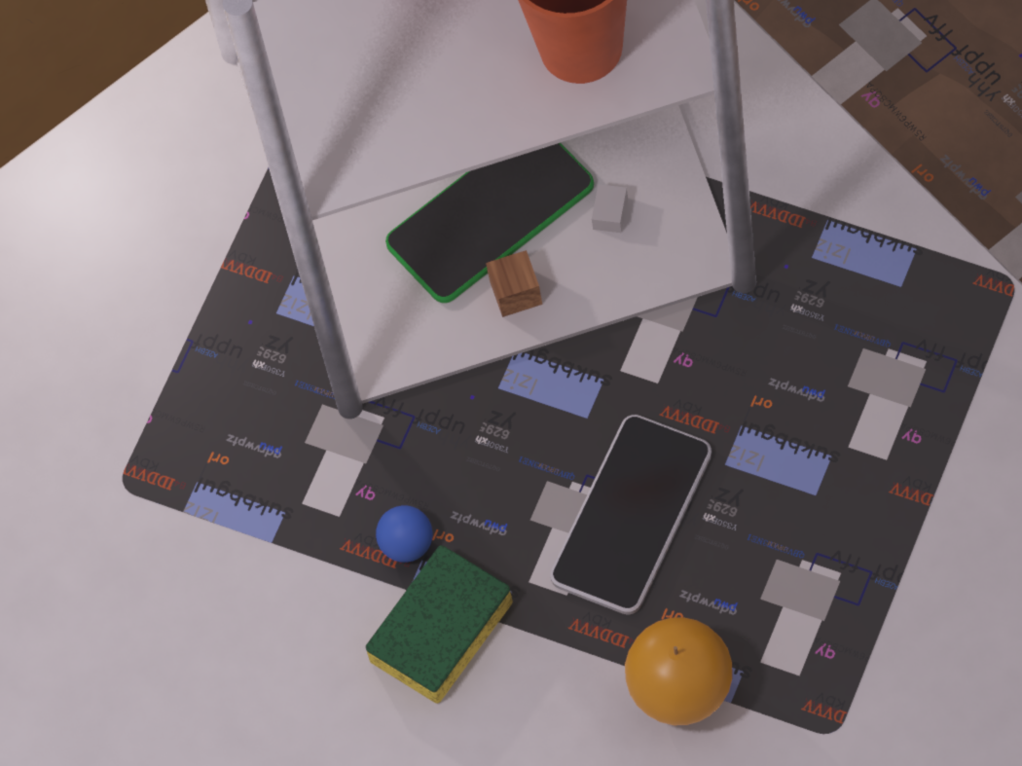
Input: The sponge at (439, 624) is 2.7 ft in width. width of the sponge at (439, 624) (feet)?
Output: 2.7 ft can't be right. It looks like about 0.2 ft.
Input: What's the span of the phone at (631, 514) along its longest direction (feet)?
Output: It's 0.5 ft long.
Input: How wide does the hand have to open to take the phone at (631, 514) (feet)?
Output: About 0.2 ft across.
